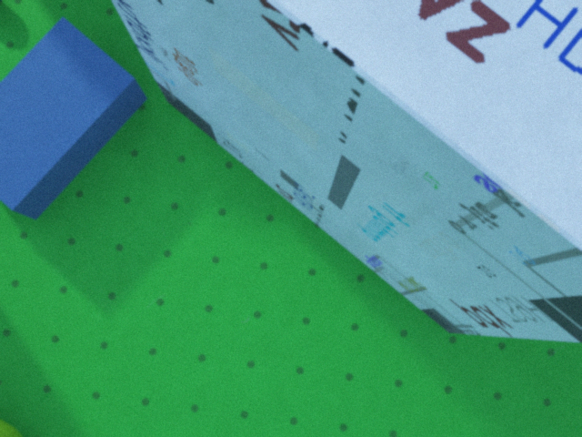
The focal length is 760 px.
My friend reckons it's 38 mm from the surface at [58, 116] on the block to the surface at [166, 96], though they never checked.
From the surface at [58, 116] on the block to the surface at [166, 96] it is 47 mm.
